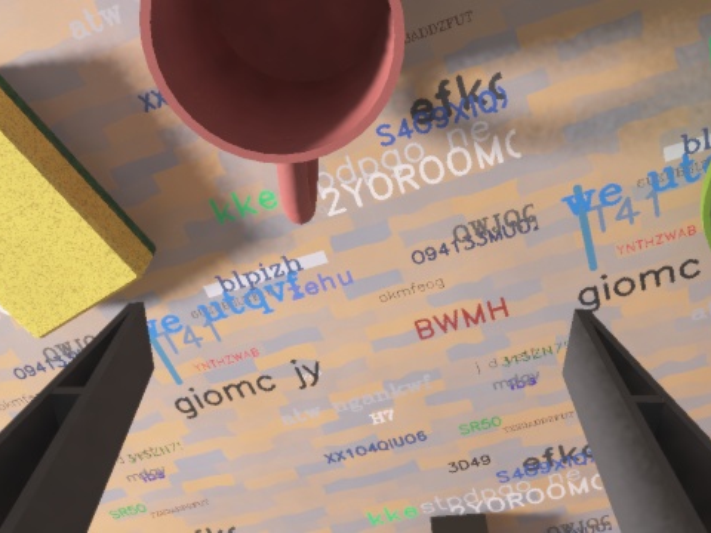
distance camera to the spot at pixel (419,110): 11.5 in
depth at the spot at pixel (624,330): 13.7 in
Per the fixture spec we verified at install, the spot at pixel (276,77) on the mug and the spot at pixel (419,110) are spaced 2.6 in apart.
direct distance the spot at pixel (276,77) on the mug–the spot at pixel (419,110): 2.6 in
